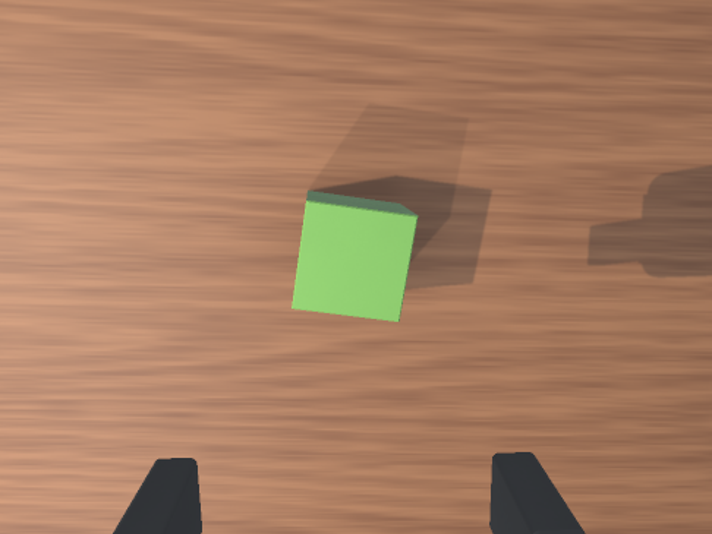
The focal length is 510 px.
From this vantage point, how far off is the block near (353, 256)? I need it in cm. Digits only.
18.5
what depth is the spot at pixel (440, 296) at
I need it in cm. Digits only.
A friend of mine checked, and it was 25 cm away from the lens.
25
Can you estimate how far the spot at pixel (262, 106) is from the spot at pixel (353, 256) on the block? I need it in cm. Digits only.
8.3
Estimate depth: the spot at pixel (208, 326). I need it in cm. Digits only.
24.4
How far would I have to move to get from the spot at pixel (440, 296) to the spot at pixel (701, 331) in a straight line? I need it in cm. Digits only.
13.5
